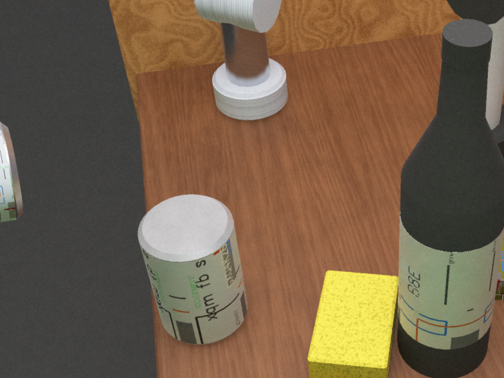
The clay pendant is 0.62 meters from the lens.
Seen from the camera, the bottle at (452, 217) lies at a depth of 0.59 meters.
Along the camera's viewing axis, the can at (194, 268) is 0.67 meters out.
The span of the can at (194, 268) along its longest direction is 0.13 meters.
